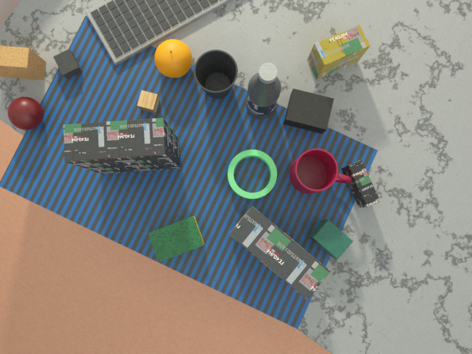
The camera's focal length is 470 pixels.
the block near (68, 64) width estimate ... 3.9 cm
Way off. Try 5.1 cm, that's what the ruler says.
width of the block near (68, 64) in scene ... 5.1 cm
